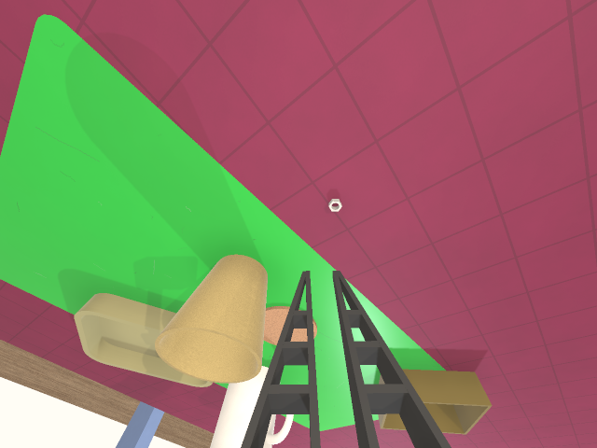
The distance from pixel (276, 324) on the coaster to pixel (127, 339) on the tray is 243 millimeters.
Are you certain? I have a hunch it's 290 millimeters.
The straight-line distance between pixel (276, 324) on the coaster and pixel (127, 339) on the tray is 243 millimeters.
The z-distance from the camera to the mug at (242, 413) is 316 millimeters.
